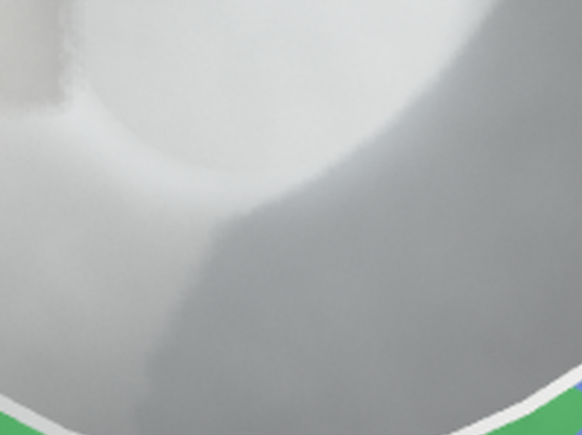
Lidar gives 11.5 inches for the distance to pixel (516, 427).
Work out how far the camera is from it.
11.5 inches.
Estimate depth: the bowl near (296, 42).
9.6 inches.
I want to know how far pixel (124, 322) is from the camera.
9.5 inches.
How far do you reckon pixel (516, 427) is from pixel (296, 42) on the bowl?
4.2 inches.
